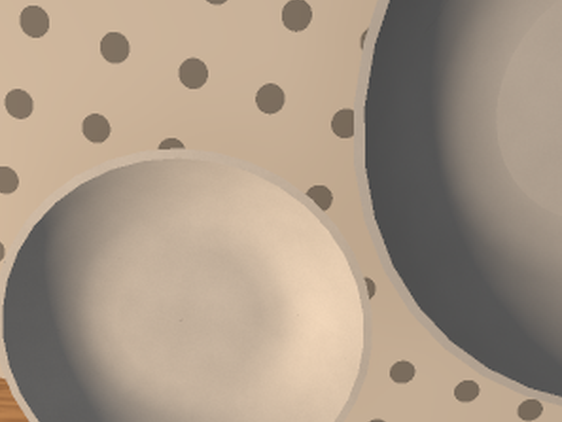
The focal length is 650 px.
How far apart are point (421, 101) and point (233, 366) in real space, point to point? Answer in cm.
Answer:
11.5 centimeters
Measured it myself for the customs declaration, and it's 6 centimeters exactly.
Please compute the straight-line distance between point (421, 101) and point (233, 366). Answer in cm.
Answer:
6 centimeters
